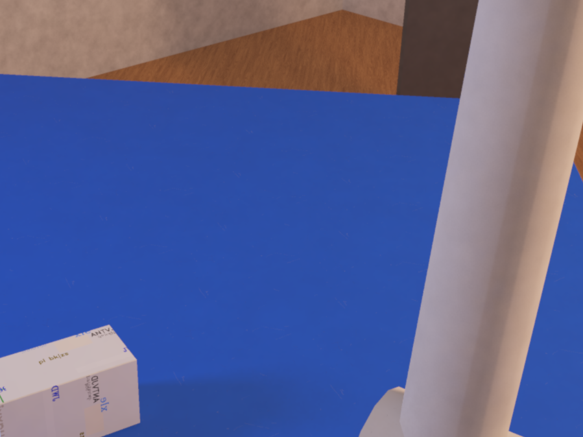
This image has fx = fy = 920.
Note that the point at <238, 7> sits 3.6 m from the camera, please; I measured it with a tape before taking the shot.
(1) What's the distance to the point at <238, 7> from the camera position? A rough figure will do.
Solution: 3.6 m.
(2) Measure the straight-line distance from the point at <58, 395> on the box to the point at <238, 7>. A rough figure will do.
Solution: About 3.06 m.
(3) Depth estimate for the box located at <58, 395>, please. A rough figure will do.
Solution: About 0.7 m.
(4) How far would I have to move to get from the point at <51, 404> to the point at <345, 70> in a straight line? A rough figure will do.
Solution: About 2.75 m.
